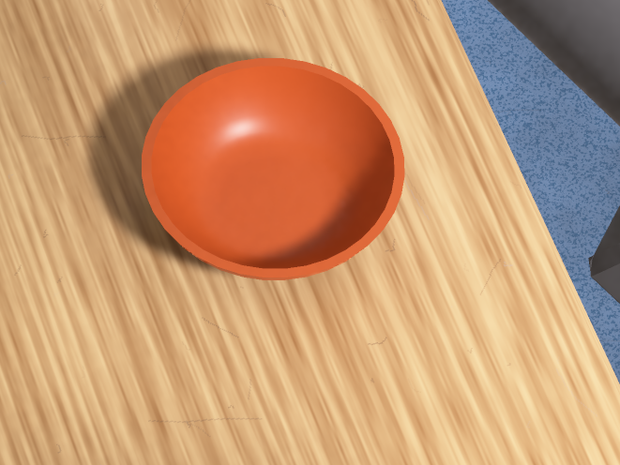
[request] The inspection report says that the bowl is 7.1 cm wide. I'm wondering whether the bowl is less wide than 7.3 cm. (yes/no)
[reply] Yes
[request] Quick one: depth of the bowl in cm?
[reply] 101.3 cm
